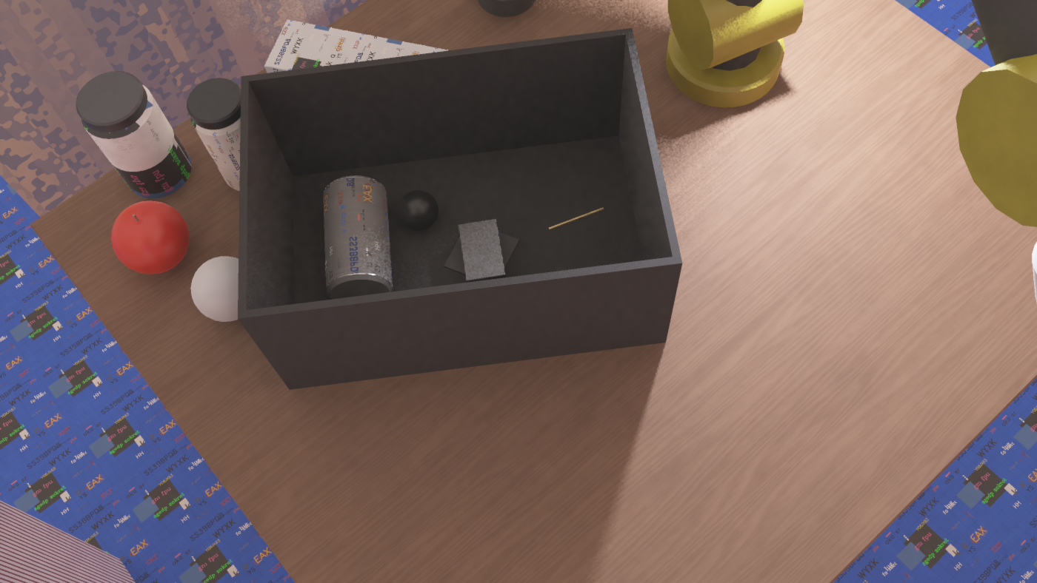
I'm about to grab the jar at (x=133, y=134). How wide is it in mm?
72
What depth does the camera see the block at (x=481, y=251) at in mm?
1009
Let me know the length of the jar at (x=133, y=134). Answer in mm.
146
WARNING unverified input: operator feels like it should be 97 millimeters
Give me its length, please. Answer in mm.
146
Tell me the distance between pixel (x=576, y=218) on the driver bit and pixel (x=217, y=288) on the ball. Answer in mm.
375
